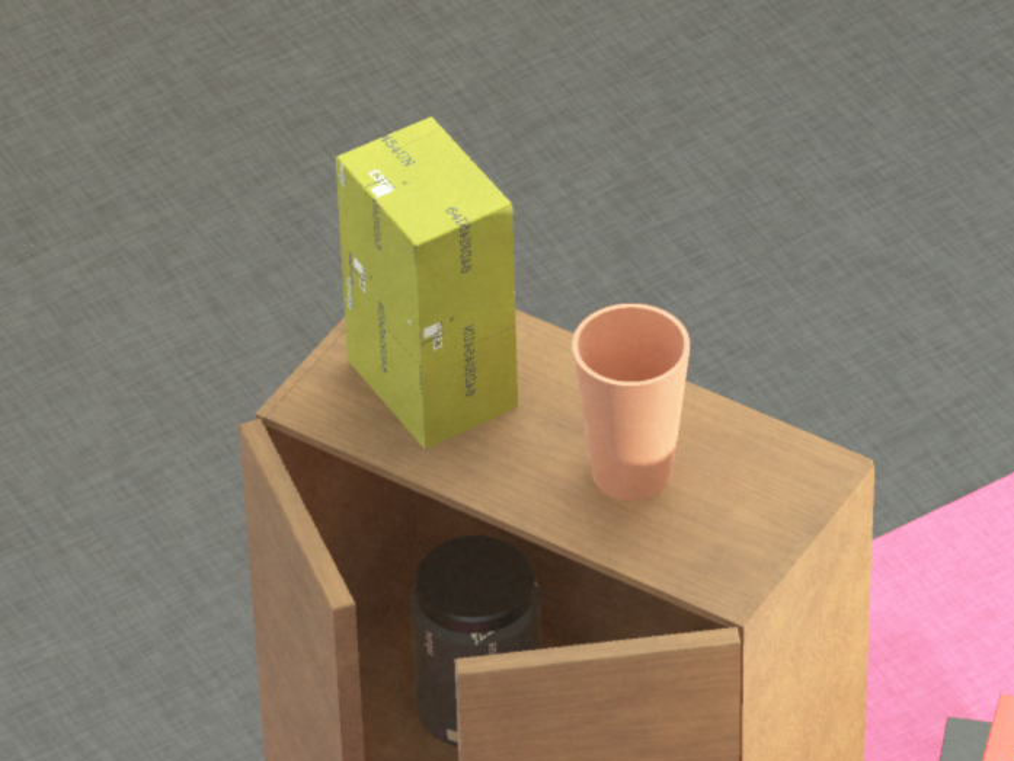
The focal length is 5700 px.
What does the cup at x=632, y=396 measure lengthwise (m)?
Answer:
The span of the cup at x=632, y=396 along its longest direction is 0.12 m.
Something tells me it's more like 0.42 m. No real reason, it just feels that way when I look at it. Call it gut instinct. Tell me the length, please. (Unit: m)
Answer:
Along its longest axis, the cup at x=632, y=396 measures 0.12 m.
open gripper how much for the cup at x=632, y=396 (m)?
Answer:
The width of the cup at x=632, y=396 is 0.06 m.
